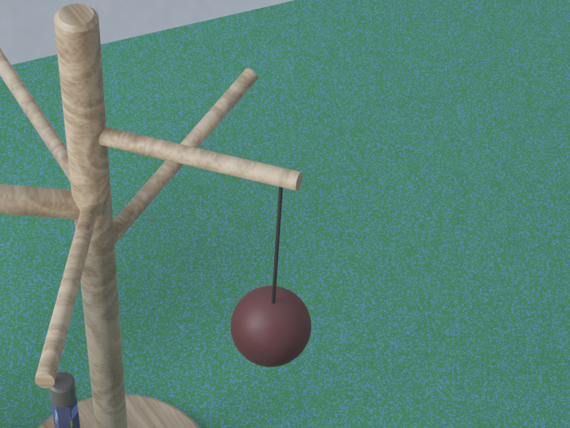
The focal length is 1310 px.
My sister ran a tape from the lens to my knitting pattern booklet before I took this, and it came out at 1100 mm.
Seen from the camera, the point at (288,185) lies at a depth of 563 mm.
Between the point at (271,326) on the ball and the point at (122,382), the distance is 138 mm.
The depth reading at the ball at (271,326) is 625 mm.
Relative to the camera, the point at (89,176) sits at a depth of 601 mm.
